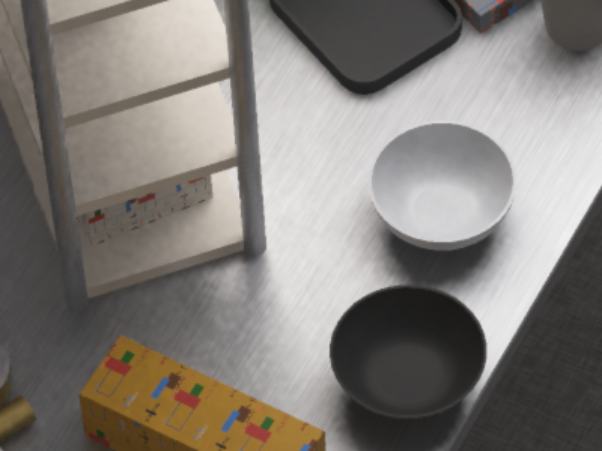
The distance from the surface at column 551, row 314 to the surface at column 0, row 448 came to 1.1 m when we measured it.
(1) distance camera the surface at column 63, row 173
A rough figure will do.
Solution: 3.3 m
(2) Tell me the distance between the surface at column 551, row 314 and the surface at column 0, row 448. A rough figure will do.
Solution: 1.1 m
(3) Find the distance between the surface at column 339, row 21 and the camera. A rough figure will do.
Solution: 3.7 m
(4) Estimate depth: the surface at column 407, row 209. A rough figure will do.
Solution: 3.6 m
